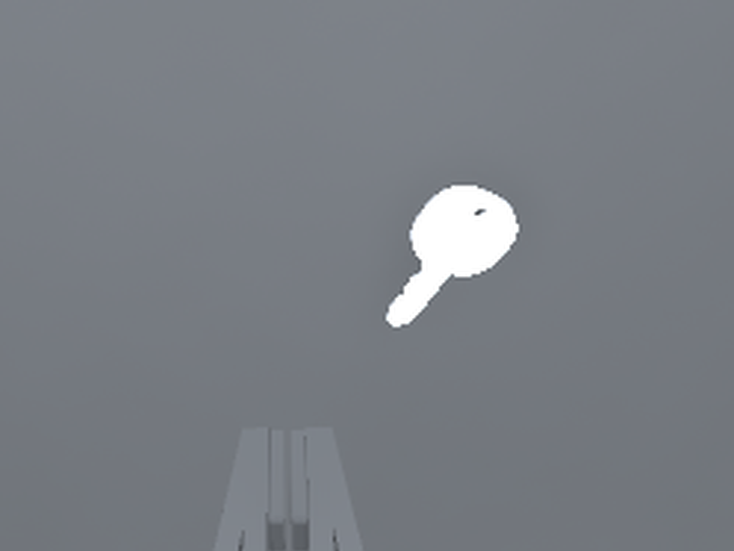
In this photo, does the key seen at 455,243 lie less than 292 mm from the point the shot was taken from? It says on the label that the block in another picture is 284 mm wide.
Yes
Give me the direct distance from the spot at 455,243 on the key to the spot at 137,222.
Roughly 69 mm
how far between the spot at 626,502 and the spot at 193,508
Roughly 124 mm
